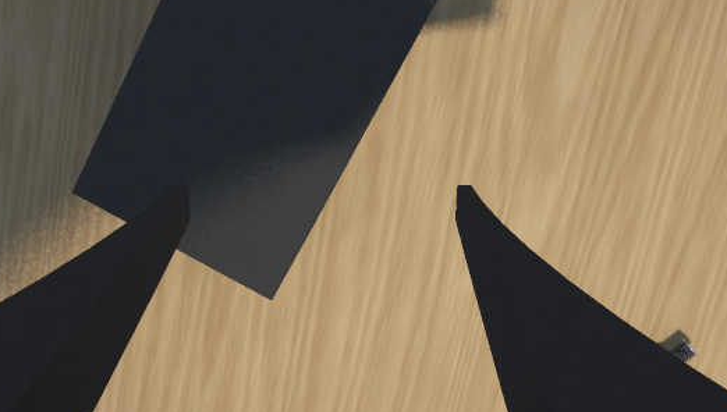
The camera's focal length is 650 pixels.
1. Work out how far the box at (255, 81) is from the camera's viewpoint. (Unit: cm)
I'd say 25.7 centimetres.
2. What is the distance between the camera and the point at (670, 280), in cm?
Looks like 36.3 centimetres.
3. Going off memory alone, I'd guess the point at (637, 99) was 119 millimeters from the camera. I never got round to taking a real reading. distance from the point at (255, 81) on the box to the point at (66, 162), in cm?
That's roughly 17.4 centimetres.
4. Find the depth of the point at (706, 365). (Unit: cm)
37.3 centimetres.
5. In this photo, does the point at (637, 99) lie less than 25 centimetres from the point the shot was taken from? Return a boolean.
False
